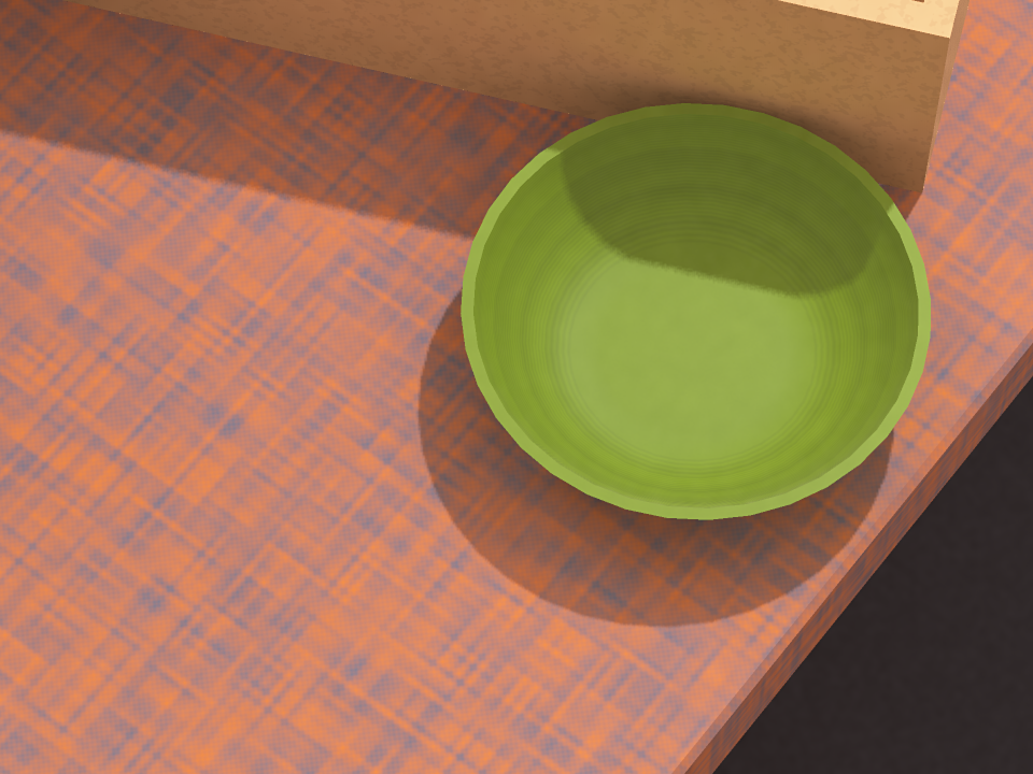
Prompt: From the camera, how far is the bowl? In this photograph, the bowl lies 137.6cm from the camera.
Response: 137.6cm

